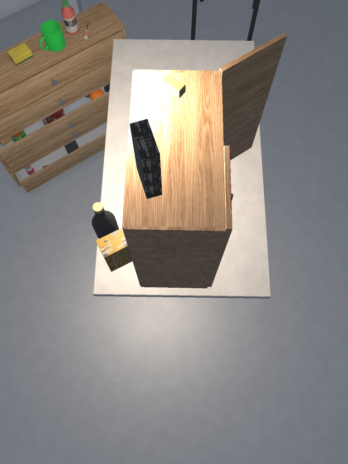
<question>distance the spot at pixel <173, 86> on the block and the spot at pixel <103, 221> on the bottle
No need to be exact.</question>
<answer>approx. 47 centimeters</answer>
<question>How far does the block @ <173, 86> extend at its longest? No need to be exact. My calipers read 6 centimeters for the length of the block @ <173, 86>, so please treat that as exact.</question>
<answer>6 centimeters</answer>
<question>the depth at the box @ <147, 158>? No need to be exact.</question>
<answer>approx. 77 centimeters</answer>
